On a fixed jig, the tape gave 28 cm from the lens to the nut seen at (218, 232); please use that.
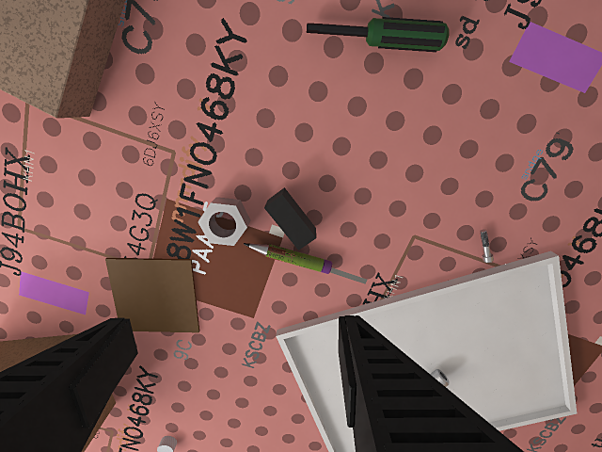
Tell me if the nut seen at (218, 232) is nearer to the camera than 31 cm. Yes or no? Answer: yes
